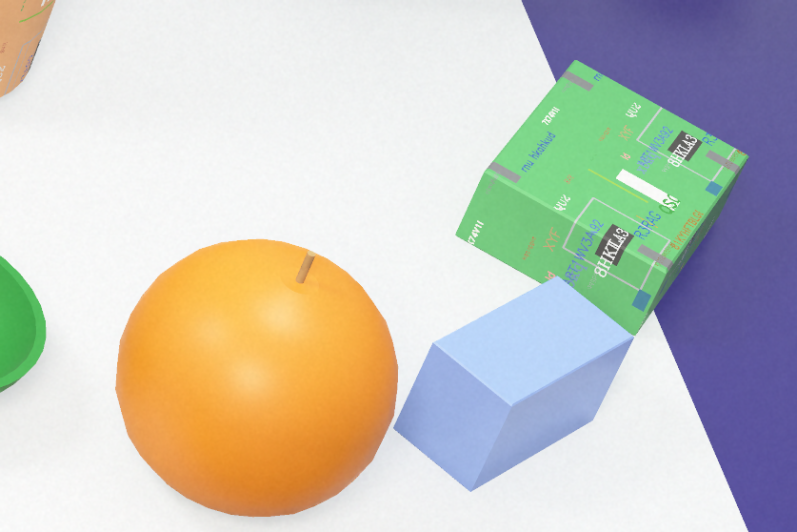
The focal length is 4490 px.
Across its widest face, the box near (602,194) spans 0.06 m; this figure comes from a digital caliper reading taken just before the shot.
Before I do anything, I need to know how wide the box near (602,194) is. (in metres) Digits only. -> 0.06
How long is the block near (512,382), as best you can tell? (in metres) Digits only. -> 0.06
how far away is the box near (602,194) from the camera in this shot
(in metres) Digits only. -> 1.22
